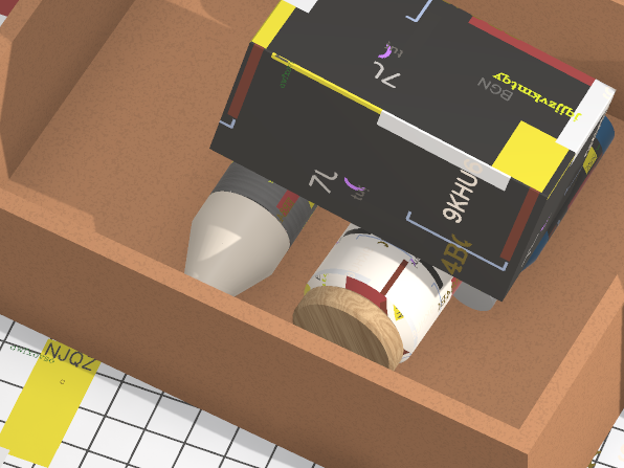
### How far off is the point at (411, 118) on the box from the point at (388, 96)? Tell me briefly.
~0.02 meters

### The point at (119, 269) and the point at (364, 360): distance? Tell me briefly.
About 0.15 meters, straight-line.

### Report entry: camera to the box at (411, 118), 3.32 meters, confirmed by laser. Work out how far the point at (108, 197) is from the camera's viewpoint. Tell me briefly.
3.54 meters.

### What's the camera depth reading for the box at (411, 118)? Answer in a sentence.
The stated value is 3.32 meters.

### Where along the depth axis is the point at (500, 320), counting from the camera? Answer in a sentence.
The depth is 3.48 meters.

